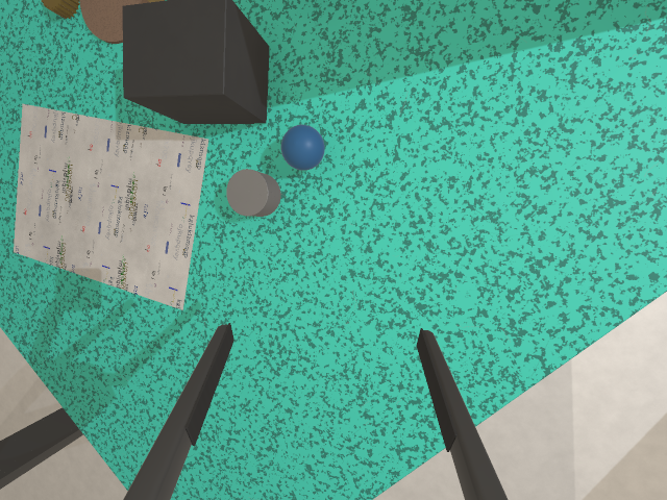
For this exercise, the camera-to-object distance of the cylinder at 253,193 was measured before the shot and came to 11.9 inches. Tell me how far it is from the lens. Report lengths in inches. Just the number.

11.9

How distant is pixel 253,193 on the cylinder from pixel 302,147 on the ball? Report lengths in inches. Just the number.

2.7

